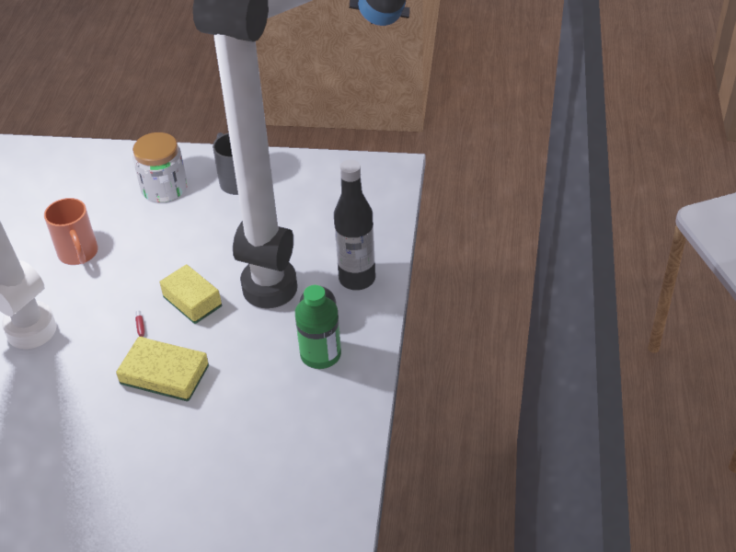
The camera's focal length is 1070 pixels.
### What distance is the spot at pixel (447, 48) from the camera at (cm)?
367.7

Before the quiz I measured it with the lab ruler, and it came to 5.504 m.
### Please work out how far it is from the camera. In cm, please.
550.4

